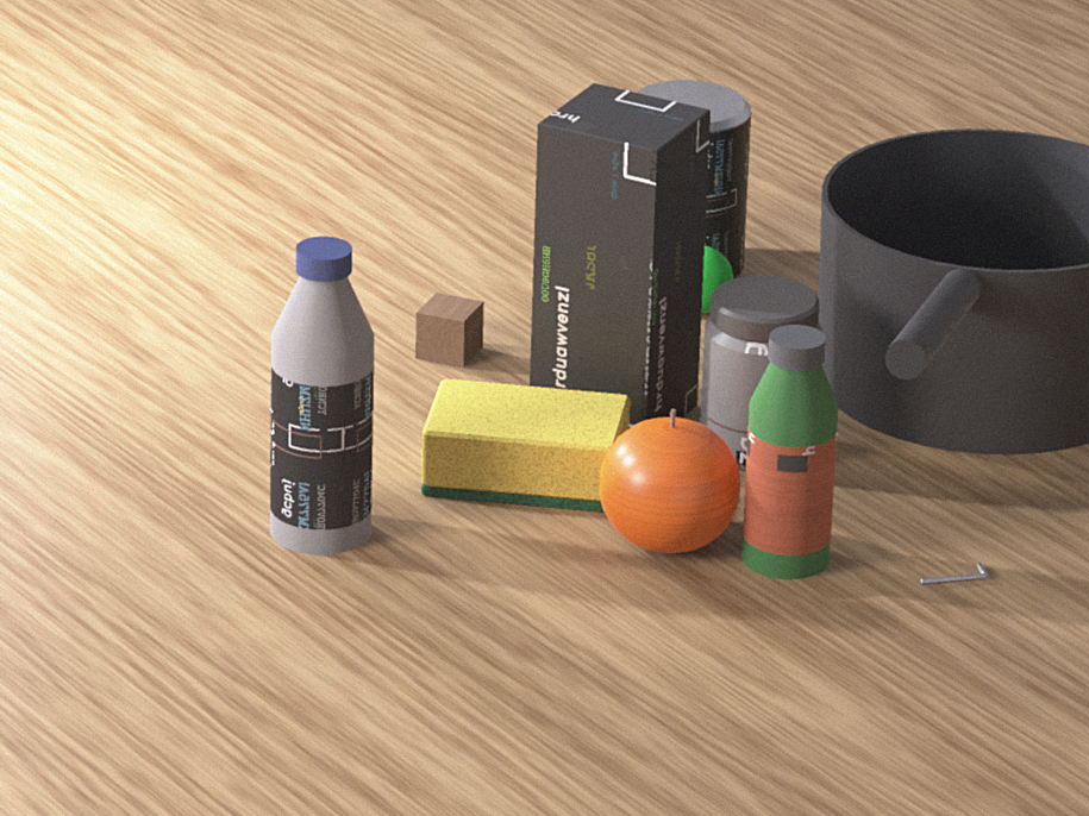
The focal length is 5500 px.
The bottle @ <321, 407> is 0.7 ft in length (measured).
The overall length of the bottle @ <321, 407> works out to 0.7 ft.
